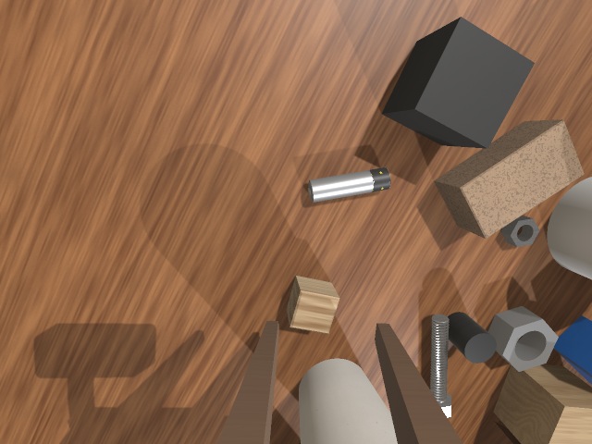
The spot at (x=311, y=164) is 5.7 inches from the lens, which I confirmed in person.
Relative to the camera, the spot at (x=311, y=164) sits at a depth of 5.7 inches.
